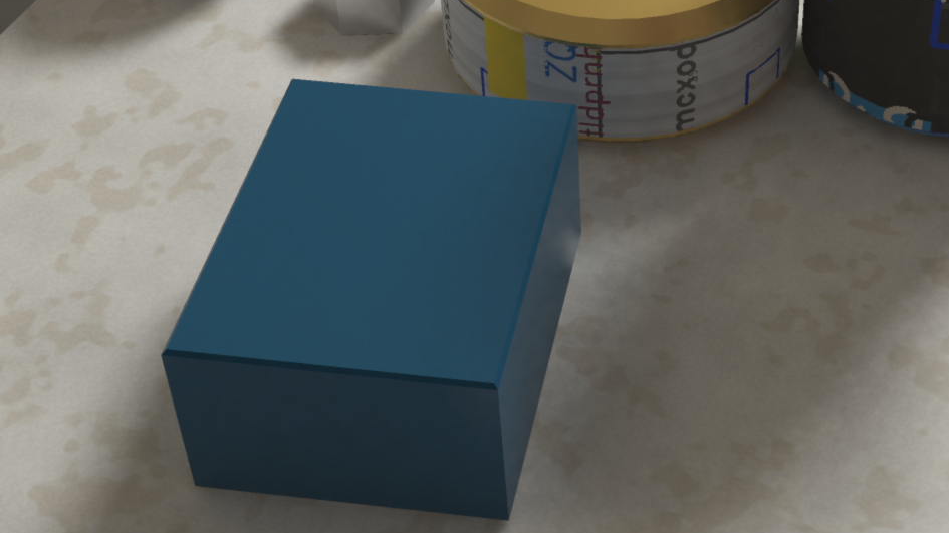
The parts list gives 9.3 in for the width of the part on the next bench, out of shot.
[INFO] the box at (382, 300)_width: 2.8 in
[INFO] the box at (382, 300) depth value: 12.5 in
